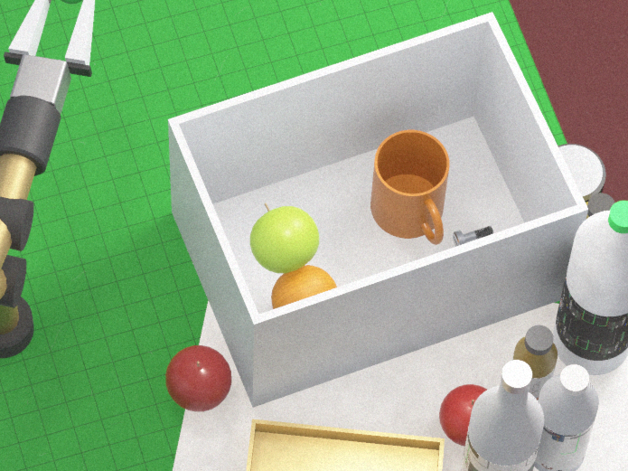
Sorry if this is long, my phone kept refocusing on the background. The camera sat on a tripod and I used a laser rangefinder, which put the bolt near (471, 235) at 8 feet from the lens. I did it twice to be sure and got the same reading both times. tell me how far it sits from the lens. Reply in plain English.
8 feet.
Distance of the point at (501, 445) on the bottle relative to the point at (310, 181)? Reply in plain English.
I get 1.2 feet.
